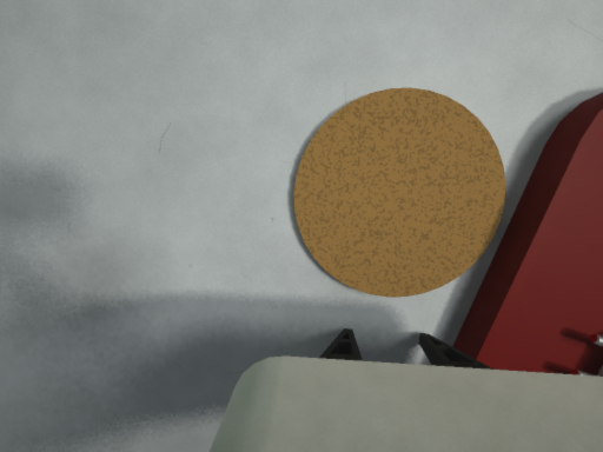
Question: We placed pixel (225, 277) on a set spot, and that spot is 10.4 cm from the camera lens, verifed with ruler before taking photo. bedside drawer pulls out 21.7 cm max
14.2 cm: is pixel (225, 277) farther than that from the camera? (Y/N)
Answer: N

